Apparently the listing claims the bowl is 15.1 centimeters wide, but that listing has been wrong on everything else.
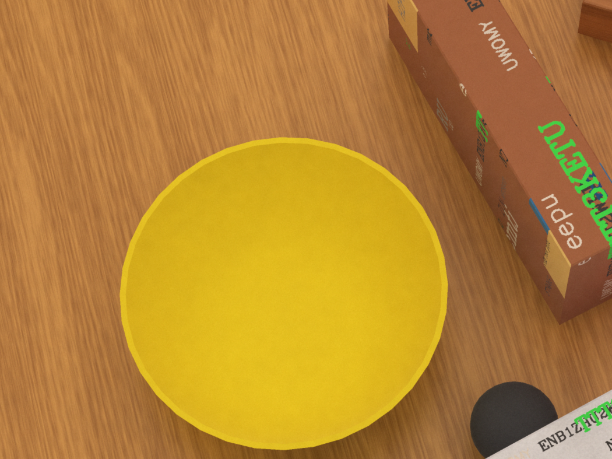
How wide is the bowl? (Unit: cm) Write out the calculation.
Distance ~ 98.2 cm
Edge pixels: (169, 407), (397, 179)
Span in pixels = sqrt((397 - 169)**2 + (407 - 179)**2) = 322 px
Focal length ~ 2000 px
Physical span = distance * span in pixels / focal length = 98.2 * 322 / 2000 = 15.8 cm
